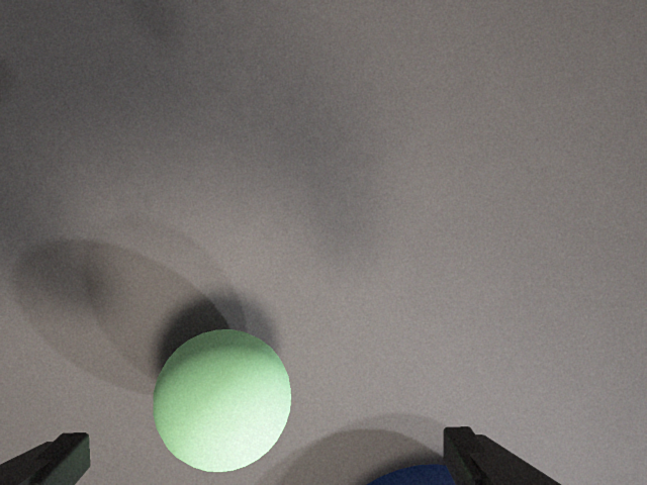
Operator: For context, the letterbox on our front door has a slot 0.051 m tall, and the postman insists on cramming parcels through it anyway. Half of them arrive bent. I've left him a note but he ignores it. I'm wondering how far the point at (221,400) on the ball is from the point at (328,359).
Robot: 0.058 m
